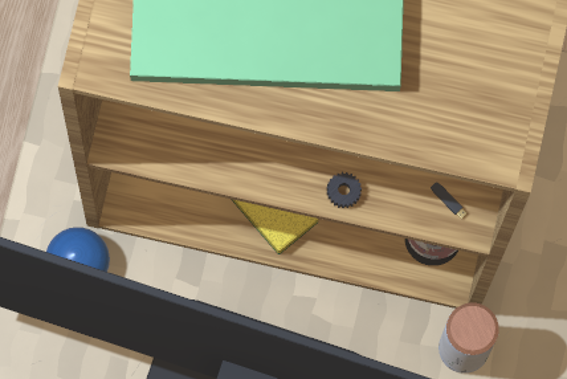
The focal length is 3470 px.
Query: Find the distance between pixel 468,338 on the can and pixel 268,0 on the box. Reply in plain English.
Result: 0.61 m or so.
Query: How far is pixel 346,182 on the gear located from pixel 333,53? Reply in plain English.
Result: About 0.33 m, straight-line.
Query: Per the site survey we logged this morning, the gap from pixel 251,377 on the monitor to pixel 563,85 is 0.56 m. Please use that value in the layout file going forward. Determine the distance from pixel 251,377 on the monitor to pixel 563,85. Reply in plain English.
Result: 0.56 m, as you mentioned.
